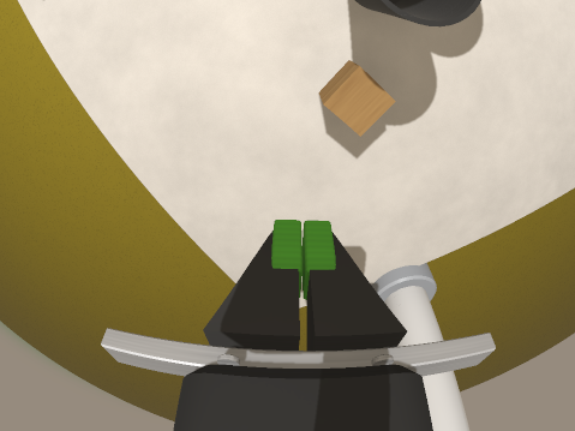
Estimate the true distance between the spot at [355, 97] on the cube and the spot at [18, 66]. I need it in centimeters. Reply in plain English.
Straight line: 126.9 cm.
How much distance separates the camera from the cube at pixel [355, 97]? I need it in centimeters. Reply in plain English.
I'd estimate 17.3 cm.
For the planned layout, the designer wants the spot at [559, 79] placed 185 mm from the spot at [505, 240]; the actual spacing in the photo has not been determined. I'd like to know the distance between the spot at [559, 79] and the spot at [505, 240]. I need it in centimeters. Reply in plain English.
Straight line: 130.6 cm.
